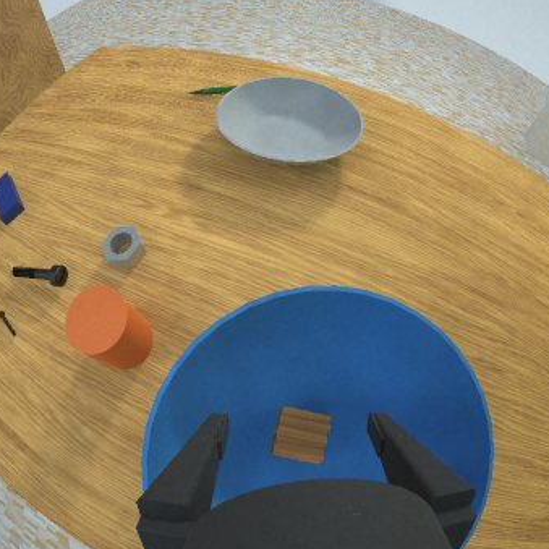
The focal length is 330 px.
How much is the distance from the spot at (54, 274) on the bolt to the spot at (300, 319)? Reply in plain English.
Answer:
Roughly 20.5 cm.
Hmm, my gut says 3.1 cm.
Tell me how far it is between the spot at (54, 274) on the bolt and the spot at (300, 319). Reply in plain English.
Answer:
It's about 20.5 cm.
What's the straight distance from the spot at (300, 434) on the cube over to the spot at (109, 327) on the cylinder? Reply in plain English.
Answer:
13.2 cm or so.
